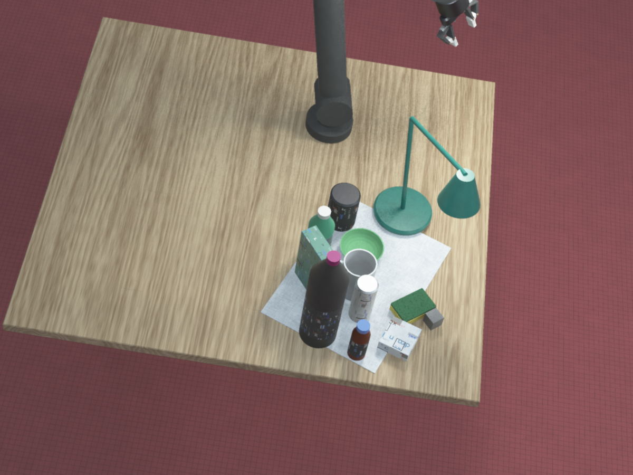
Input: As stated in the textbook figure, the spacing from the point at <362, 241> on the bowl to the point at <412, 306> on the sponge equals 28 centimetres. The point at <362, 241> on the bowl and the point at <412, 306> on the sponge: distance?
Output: 28 centimetres.
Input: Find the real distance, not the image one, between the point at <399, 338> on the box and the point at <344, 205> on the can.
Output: About 44 centimetres.
